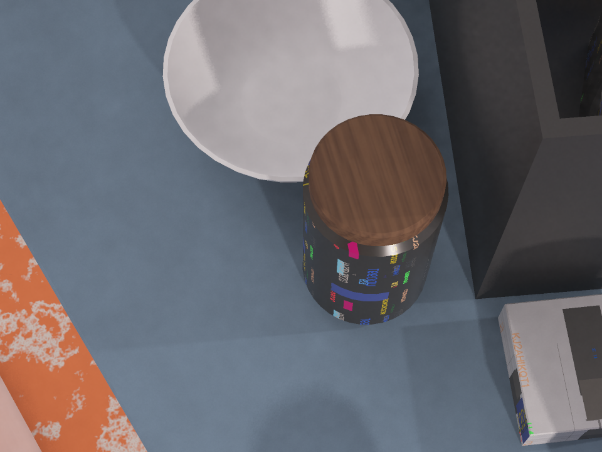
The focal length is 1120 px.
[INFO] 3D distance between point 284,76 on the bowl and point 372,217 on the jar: 8.8 inches.
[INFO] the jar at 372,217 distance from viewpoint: 23.2 inches.
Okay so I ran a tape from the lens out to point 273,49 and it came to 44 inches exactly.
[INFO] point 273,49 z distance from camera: 44 inches.
